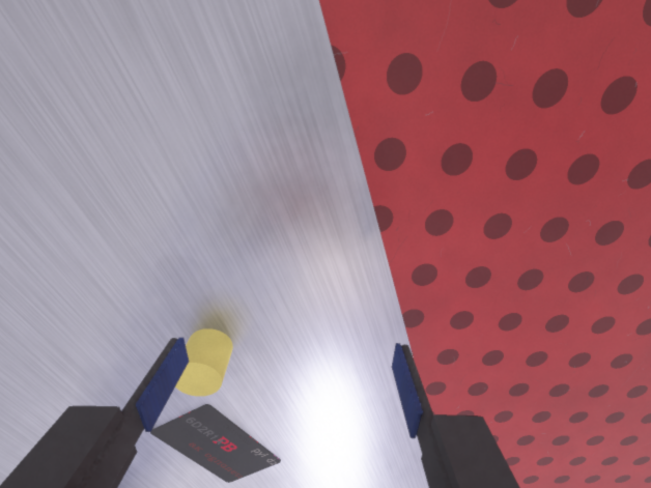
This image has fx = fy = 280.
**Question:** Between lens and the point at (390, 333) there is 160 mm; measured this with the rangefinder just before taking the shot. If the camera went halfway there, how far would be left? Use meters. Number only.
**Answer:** 0.08

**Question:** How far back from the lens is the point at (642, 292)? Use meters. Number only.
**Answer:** 0.157

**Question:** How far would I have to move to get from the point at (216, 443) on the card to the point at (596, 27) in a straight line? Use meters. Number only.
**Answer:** 0.292

